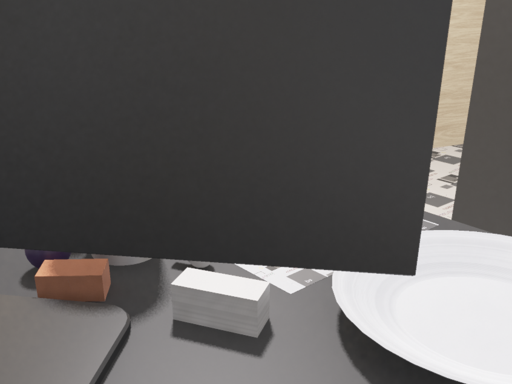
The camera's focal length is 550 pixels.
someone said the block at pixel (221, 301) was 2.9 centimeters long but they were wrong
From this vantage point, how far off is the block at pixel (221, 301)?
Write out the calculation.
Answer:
Real size ≈ 7.1 cm
Edge pixels: (171, 293), (268, 310)
Size in the image = √((268 - 171)² + (310 - 293)²) = 98 px
Distance from the camera = focal length × real size / size in the image = 550 × 7.1 / 98 = 39.8 cm
